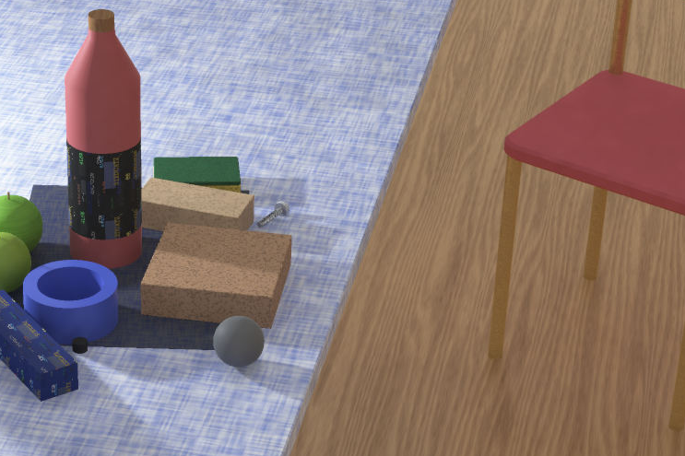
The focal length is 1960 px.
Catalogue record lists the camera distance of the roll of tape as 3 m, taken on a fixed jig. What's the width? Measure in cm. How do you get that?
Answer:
Distance = 300.0 cm (from the question)
Endpoints: (24, 302), (117, 302)
Size in pixels = 117 − 24 = 93 px
Real size = distance × size in pixels ÷ focal length = 300.0 × 93 ÷ 1960 = 14.2 cm
